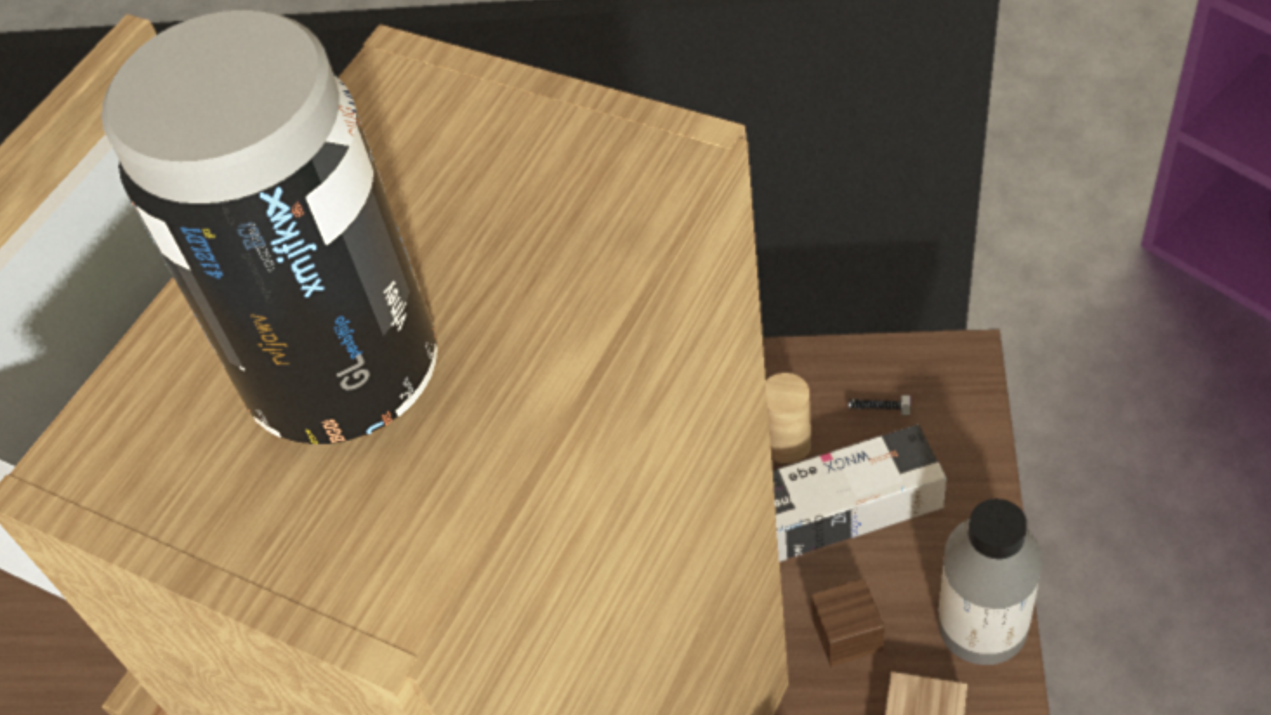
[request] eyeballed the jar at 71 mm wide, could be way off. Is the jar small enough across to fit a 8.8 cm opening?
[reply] Yes.
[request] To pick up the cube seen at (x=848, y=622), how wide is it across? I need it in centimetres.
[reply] 3.6
